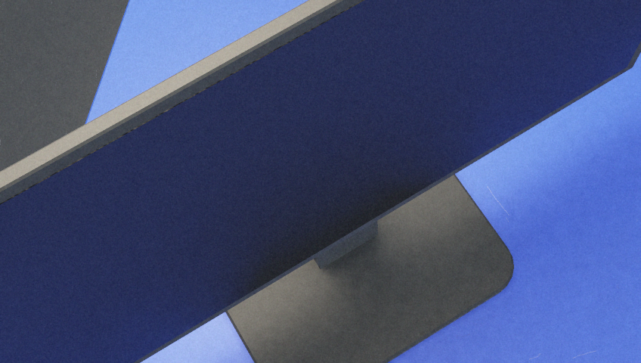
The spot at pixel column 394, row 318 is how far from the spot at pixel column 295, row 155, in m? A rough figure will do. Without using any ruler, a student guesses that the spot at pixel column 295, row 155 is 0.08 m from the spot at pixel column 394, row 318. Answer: 0.27 m.
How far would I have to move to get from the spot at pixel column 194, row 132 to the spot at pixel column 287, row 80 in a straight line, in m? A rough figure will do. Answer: 0.05 m.
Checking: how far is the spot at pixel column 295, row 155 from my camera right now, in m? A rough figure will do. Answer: 0.48 m.
